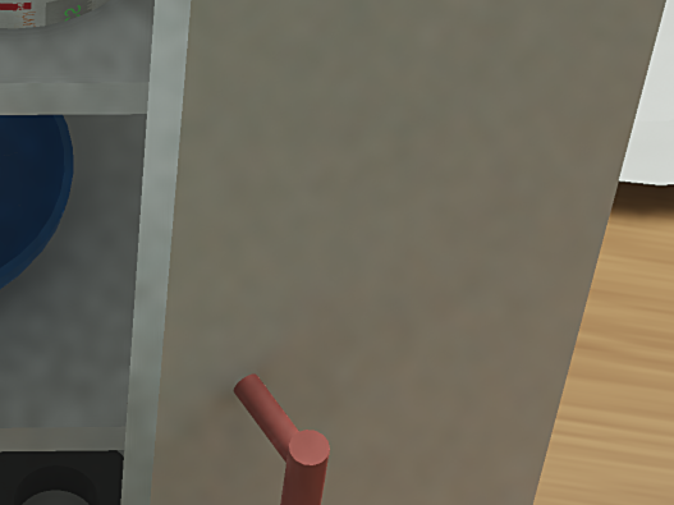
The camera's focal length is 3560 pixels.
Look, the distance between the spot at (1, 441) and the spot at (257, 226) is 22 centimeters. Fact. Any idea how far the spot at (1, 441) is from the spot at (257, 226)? 22 centimeters
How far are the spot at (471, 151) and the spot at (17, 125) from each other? roughly 22.9 centimeters
